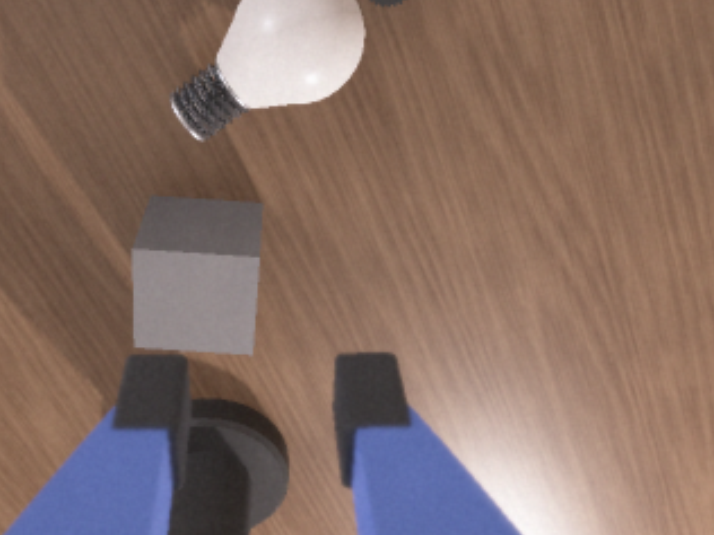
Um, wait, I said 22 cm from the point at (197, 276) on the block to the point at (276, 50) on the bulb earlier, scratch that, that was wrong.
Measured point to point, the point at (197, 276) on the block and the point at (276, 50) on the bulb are 10 cm apart.
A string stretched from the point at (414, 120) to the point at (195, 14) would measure 11 cm.
